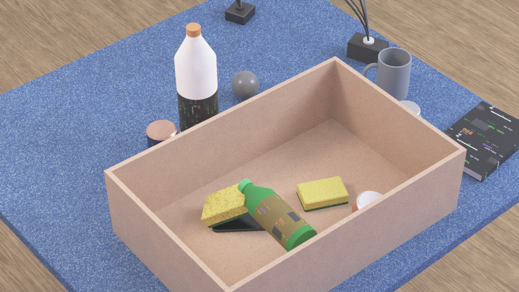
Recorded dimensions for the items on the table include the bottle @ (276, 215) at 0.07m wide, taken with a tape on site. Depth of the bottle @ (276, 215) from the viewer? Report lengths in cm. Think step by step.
Actual size = 7.0 cm (your figure)
Endpoints: (261, 225), (285, 201)
Apparent size = sqrt((285 - 261)^2 + (225 - 201)^2) = 34 px
Focal length ≈ 1010 px
Depth = focal length * actual size / apparent size = 1010 * 7.0 / 34 = 207.9 cm
